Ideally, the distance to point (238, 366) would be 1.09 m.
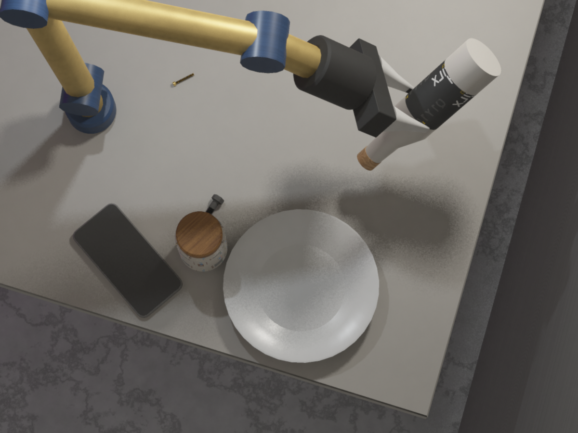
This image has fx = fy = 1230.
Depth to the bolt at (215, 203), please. 1.72 m or so.
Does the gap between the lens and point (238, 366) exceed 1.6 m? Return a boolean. true
